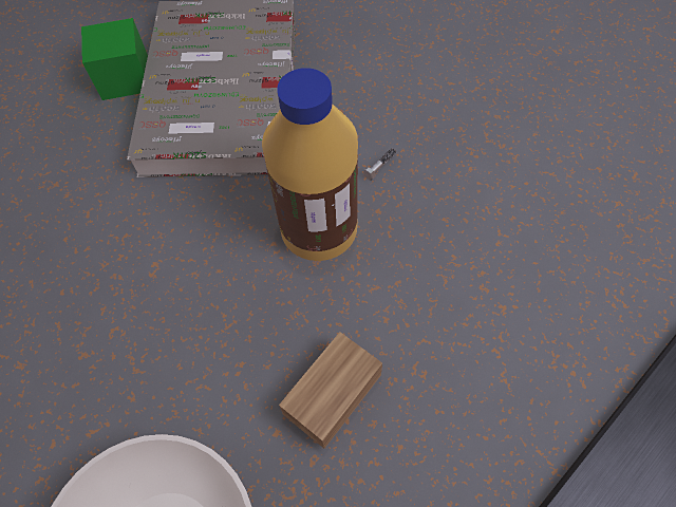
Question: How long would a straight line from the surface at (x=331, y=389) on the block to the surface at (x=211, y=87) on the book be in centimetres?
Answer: 27.6

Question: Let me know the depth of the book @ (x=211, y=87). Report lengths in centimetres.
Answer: 49.6

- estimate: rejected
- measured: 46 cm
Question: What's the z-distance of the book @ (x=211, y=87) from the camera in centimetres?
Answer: 46

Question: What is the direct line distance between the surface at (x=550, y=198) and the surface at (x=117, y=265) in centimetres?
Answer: 31.2

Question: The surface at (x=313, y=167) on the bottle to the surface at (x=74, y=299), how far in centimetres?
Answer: 19.9

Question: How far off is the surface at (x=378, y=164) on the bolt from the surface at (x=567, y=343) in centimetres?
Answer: 18.1

